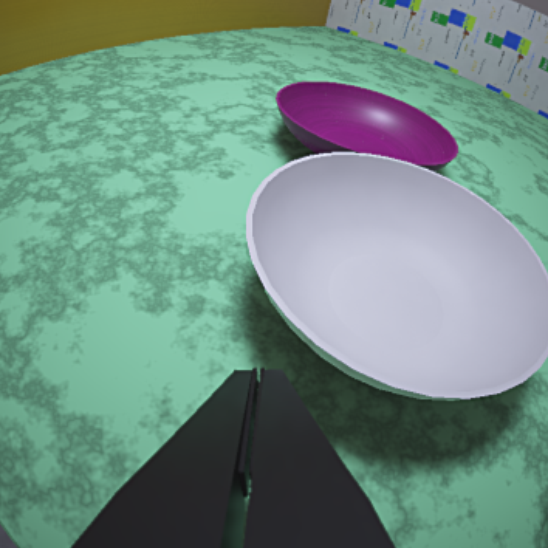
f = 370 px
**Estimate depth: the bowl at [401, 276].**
about 23.7 centimeters

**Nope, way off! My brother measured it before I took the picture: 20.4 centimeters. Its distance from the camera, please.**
20.4 centimeters

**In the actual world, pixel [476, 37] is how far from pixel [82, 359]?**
about 94.5 centimeters

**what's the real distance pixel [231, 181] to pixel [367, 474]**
about 19.6 centimeters

